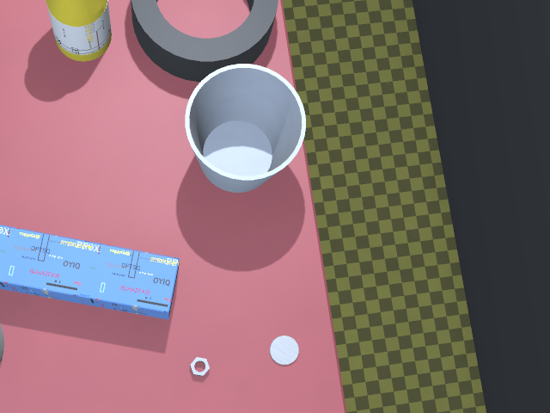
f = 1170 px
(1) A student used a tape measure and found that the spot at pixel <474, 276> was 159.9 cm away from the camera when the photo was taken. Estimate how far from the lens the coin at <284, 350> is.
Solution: 88.7 cm.
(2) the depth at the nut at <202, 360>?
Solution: 87.4 cm.
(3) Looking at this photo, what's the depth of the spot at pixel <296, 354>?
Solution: 88.7 cm.
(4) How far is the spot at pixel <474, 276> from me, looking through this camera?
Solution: 159.9 cm.
